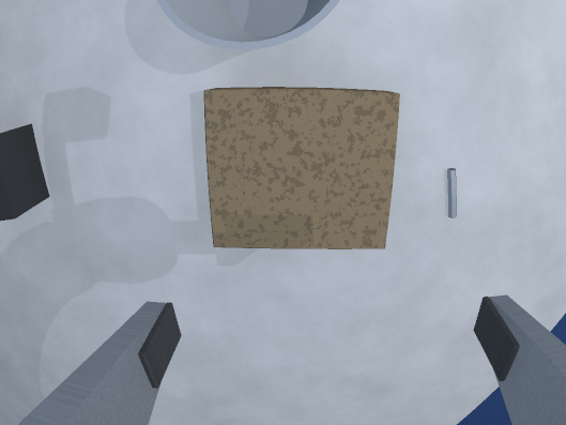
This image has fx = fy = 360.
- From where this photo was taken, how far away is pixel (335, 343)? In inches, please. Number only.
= 11.4
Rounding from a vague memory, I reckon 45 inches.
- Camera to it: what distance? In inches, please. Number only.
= 11.4
